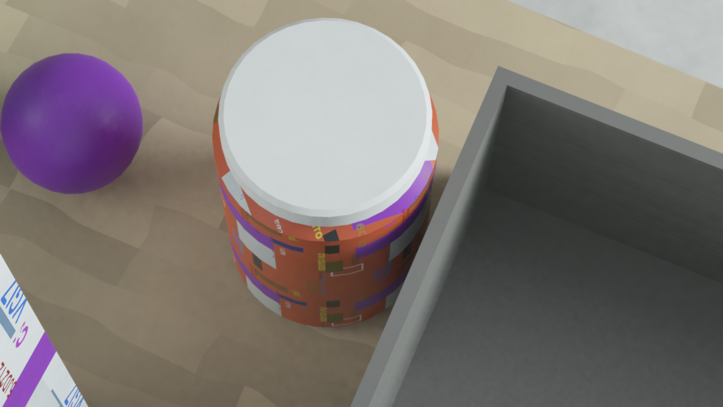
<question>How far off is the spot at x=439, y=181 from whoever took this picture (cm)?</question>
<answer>82 cm.</answer>
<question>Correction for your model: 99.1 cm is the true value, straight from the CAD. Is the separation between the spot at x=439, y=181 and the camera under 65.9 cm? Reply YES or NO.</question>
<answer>NO.</answer>
